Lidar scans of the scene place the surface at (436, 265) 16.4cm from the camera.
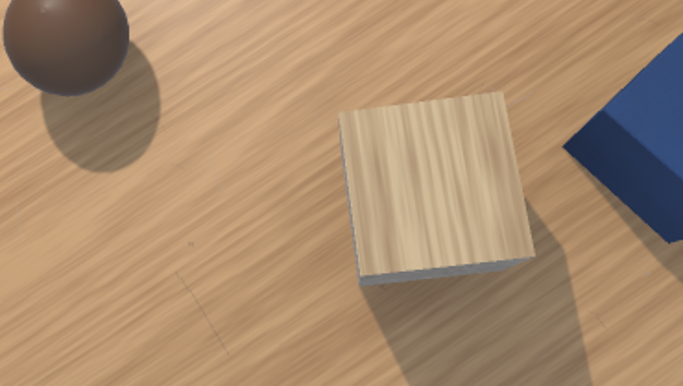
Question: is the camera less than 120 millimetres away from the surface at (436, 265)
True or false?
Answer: False.

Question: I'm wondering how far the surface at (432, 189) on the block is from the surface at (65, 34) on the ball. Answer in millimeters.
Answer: 96 millimetres.

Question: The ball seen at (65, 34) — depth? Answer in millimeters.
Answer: 180 millimetres.

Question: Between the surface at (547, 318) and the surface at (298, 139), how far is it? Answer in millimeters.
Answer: 77 millimetres.

